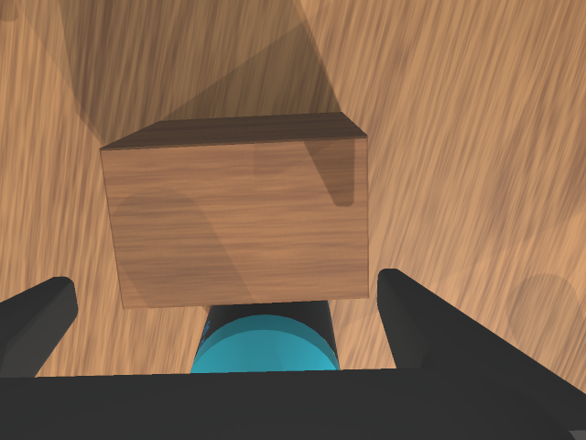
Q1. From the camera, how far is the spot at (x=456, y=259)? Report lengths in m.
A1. ~0.25 m

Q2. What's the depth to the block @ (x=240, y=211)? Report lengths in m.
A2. ~0.161 m

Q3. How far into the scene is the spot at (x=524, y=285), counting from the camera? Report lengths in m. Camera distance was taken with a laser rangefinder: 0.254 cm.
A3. That 0.254 cm doesn't fit this picture. I'd estimate 0.254 m.

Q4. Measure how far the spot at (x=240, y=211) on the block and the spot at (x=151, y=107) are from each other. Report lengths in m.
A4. ~0.093 m

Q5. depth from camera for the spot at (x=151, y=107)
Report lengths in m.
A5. ~0.23 m

